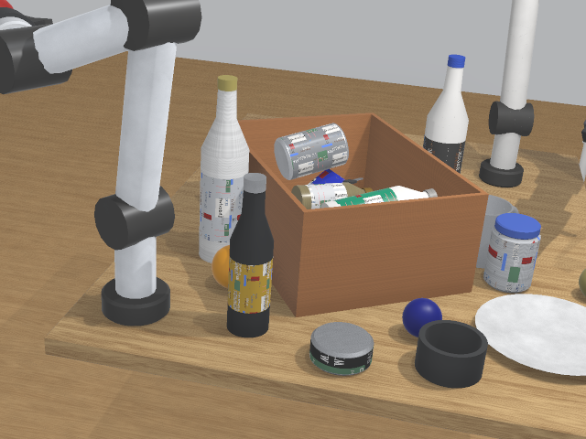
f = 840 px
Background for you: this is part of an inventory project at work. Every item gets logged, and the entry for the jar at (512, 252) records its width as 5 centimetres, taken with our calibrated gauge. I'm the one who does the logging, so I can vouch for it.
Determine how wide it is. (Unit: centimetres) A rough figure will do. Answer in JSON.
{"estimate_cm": 5}
